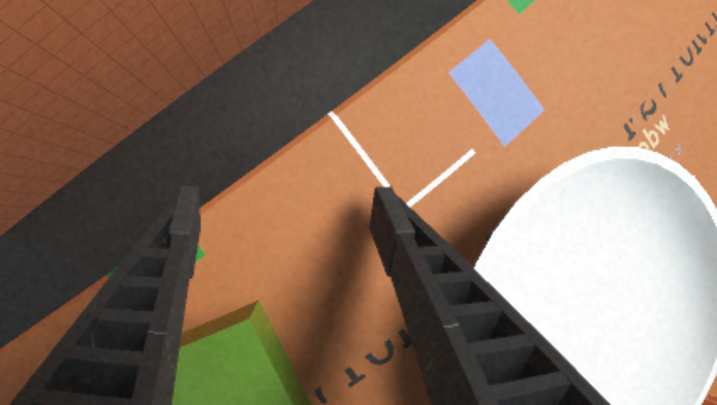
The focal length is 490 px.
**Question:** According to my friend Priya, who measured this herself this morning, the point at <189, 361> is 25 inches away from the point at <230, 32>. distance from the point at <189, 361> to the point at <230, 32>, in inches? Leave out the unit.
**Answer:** 25

